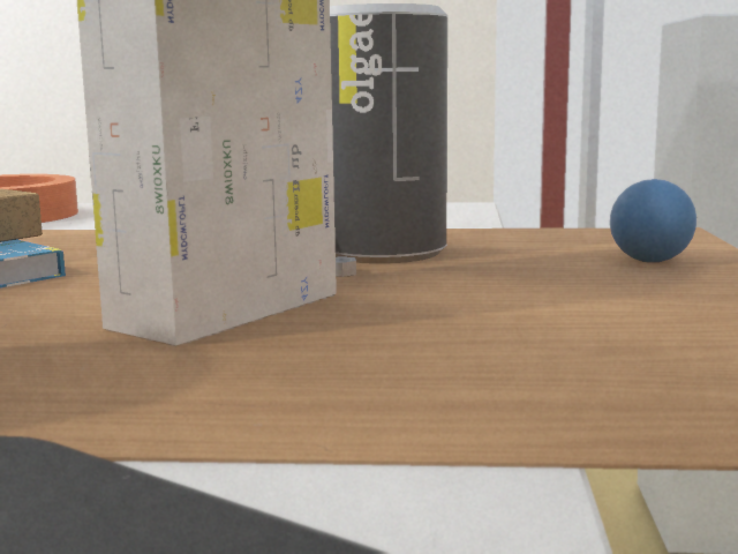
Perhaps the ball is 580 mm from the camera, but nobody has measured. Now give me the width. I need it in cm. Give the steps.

Distance ≈ 42.2 cm
Endpoints: (610, 221), (695, 221)
Span in pixels = 695 − 610 = 85 px
Focal length ≈ 900 px
True span = distance × span in pixels / focal length = 42.2 × 85 / 900 = 4.0 cm
